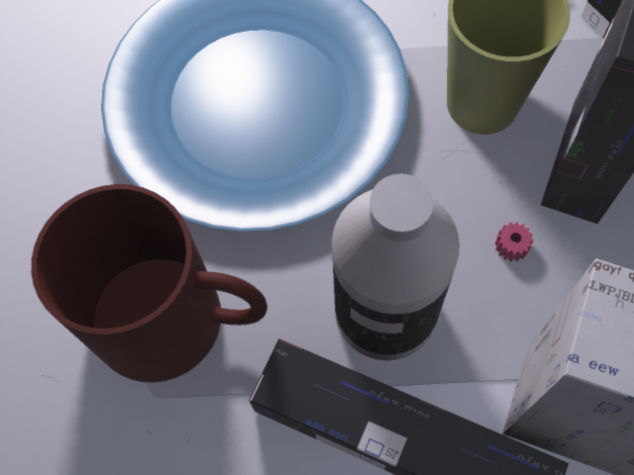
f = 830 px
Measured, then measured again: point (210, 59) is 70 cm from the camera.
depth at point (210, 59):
70 cm
